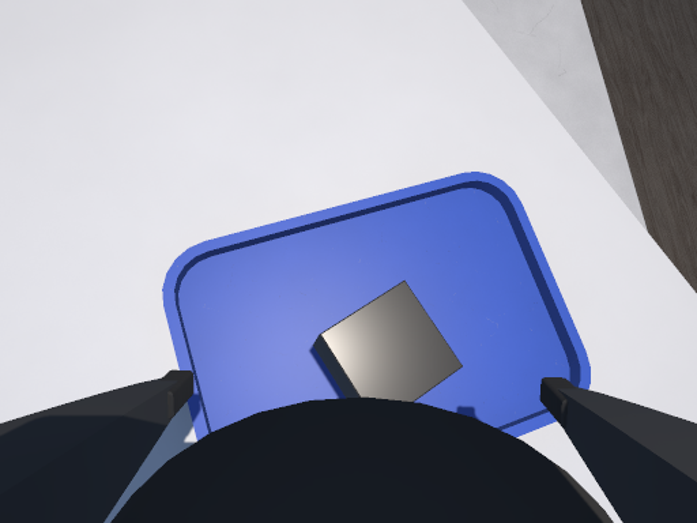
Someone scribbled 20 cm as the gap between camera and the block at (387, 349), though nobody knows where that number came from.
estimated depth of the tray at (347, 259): 24 cm
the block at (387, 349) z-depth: 19 cm
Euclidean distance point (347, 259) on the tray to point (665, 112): 163 cm
